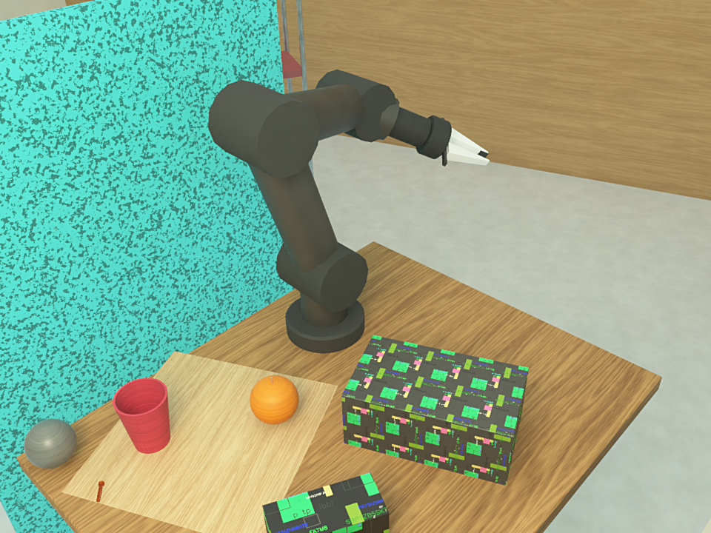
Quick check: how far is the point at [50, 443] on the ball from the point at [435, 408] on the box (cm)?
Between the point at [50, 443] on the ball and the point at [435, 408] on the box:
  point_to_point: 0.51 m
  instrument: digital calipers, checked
51
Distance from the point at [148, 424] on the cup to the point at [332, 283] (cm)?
33.2
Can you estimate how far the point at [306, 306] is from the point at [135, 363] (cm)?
48.1
